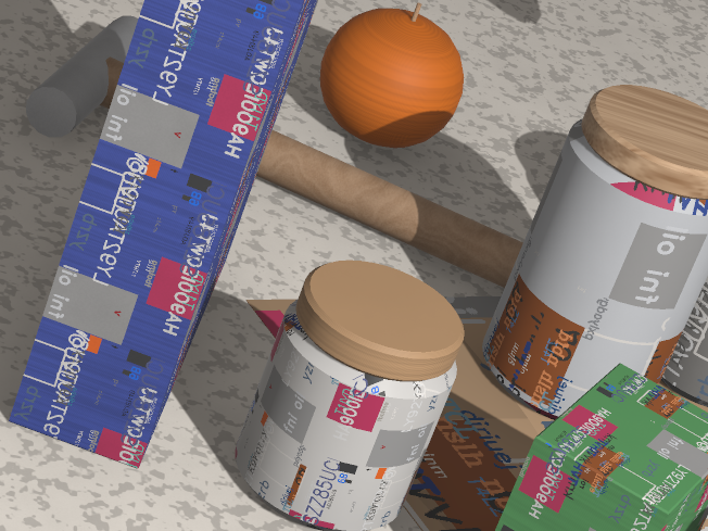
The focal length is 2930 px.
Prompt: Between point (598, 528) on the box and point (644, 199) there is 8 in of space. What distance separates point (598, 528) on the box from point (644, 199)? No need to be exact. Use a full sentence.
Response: The segment joining point (598, 528) on the box and point (644, 199) has a length of 8 in.

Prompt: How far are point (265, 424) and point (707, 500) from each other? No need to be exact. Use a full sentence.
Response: A string stretched from point (265, 424) to point (707, 500) would measure 7 in.

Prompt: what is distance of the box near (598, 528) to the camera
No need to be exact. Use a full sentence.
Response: The z-distance from the camera to the box near (598, 528) is 46 in.

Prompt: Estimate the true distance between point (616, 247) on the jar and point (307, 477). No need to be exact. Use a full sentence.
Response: A string stretched from point (616, 247) on the jar to point (307, 477) would measure 8 in.

